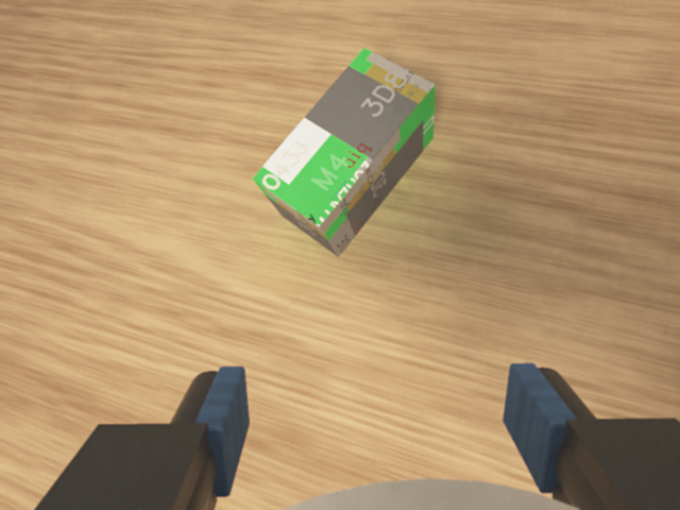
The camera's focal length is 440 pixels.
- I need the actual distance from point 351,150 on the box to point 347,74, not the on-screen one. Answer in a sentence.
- In the real scene, point 351,150 on the box and point 347,74 are separated by 6 centimeters, point to point.
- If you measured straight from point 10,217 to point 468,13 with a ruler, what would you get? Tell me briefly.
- As the crow flies, point 10,217 to point 468,13 is 43 centimeters.
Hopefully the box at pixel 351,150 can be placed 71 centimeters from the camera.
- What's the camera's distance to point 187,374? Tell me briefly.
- The camera sees point 187,374 at a depth of 32 centimeters.
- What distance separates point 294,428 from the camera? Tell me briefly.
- The distance between the lens and point 294,428 is 29 centimeters.
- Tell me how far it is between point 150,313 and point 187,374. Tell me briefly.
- From point 150,313 to point 187,374 it is 6 centimeters.
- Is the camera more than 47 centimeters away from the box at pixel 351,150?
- Nope
